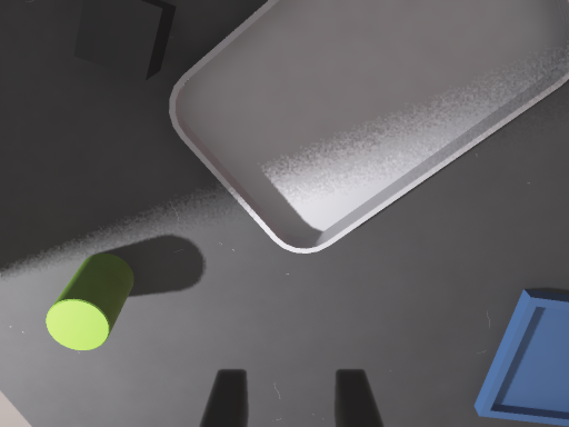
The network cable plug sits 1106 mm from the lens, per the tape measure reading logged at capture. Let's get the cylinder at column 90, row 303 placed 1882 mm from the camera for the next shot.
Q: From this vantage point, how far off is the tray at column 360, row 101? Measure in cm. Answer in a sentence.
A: In camera coordinates, the tray at column 360, row 101 has a depth of 32.9 centimetres.
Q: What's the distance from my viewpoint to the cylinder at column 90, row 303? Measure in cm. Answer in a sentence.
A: Relative to the camera, the cylinder at column 90, row 303 sits at a depth of 32 centimetres.
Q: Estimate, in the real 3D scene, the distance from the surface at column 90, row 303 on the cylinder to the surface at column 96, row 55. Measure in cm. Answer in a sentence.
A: From the surface at column 90, row 303 on the cylinder to the surface at column 96, row 55 it is 15.4 centimetres.
